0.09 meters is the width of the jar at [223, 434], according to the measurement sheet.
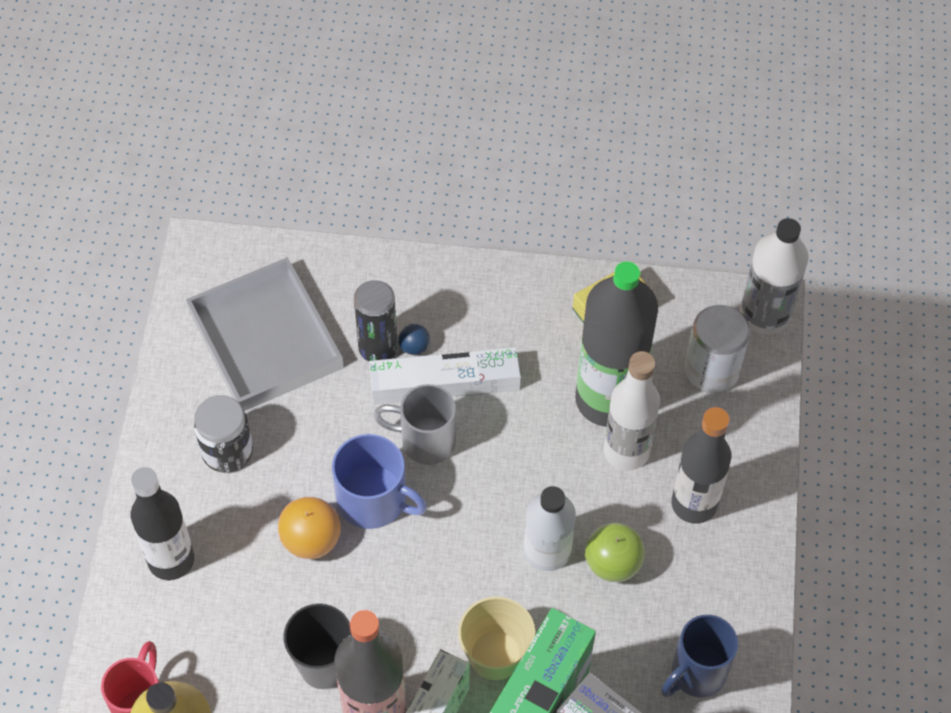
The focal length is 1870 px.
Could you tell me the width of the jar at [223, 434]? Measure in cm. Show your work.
Physical span = 9.0 cm (your figure)
Answer: 9.0 cm
